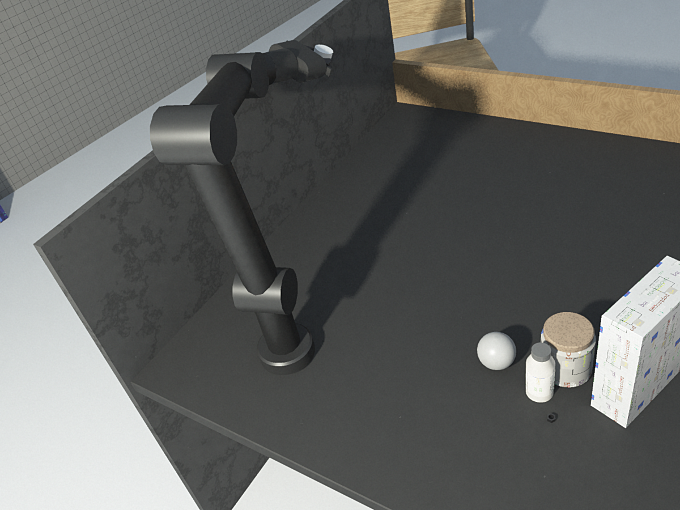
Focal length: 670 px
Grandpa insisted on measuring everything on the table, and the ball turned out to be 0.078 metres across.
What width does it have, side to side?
0.078 metres

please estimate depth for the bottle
1.286 metres

